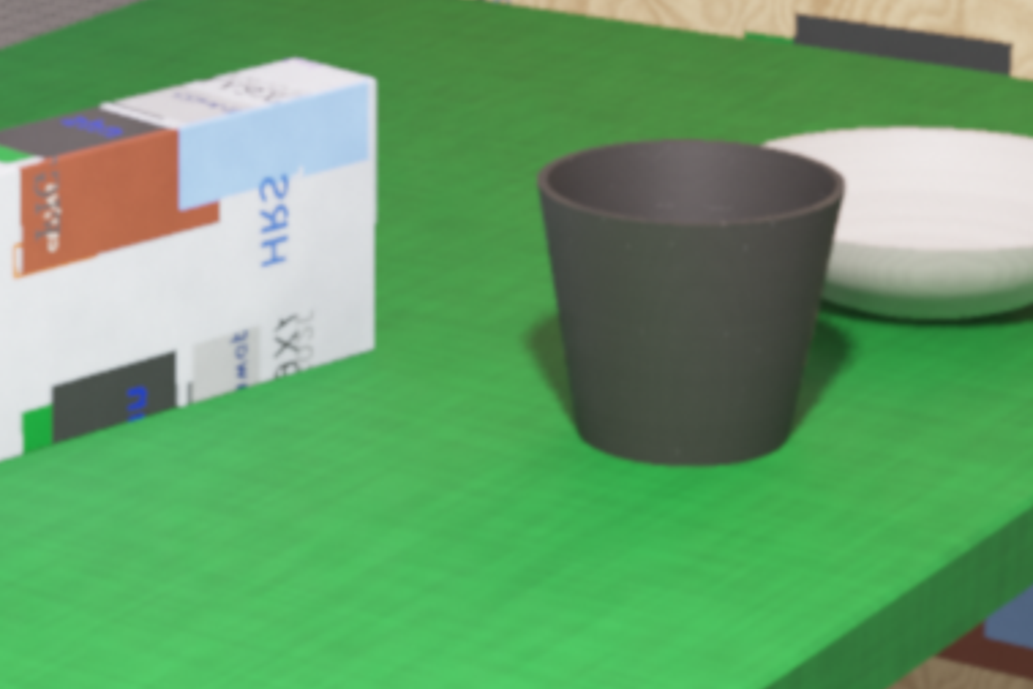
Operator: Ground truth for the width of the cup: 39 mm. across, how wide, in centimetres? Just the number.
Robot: 3.9
